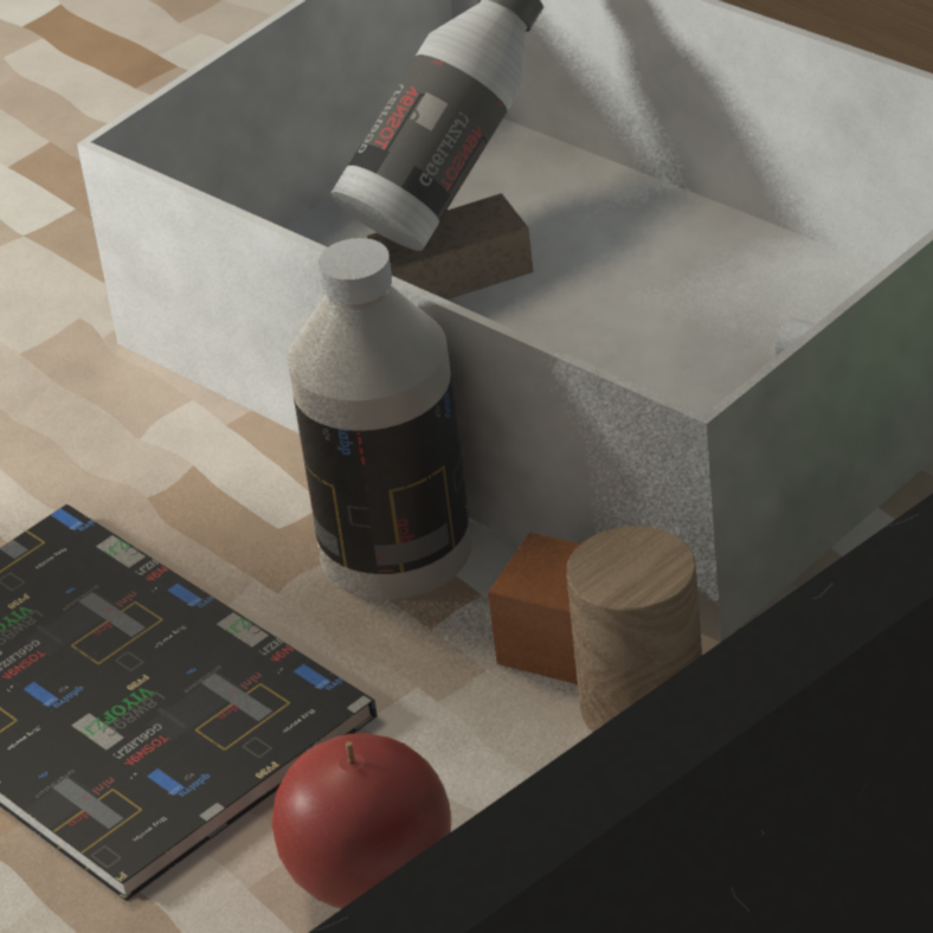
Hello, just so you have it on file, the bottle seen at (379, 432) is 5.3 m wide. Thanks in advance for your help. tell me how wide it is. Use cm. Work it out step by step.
5.3 m can't be right, so I'll go by the picture.
Distance ~ 143.1 cm
Edge pixels: (298, 430), (454, 406)
Span in the image = sqrt((454 - 298)**2 + (430 - 406)**2) = 158 px
Focal length ~ 3310 px
True span = distance * span in the image / focal length = 143.1 * 158 / 3310 = 6.8 cm
